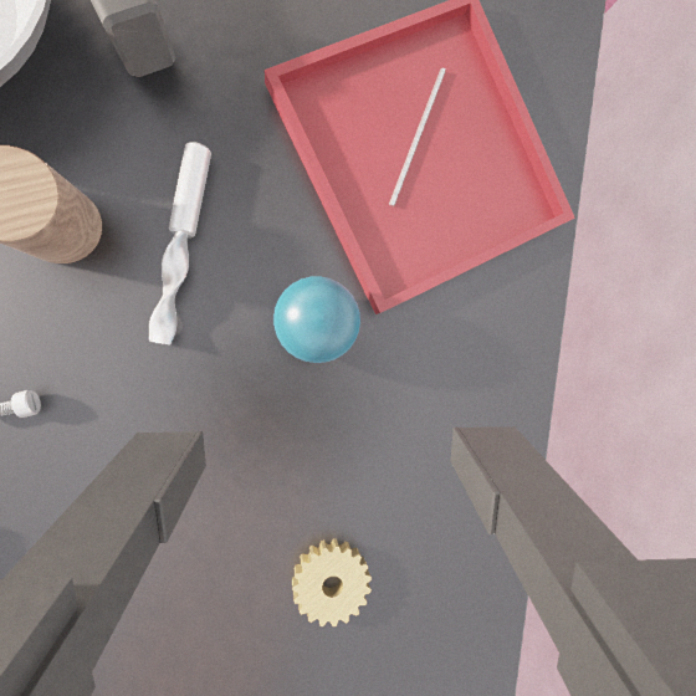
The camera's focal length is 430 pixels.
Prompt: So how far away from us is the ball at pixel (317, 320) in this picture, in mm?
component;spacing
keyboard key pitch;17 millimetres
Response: 179 millimetres.

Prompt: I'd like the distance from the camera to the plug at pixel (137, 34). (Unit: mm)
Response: 181 millimetres.

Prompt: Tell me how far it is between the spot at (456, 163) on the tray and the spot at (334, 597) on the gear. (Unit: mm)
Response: 230 millimetres.

